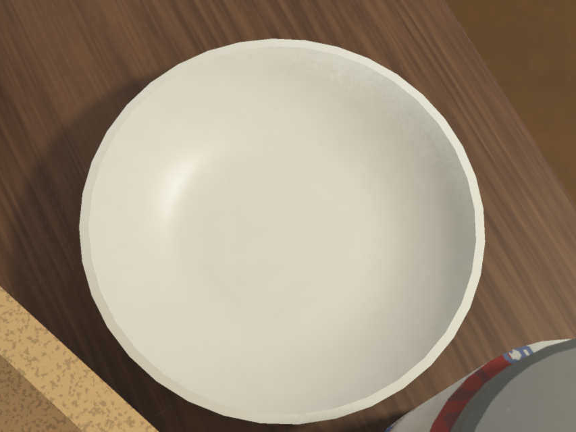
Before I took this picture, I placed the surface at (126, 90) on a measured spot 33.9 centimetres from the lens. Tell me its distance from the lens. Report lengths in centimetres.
33.9
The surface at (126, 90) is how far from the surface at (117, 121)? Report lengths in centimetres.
3.9
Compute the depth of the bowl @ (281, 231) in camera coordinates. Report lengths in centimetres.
32
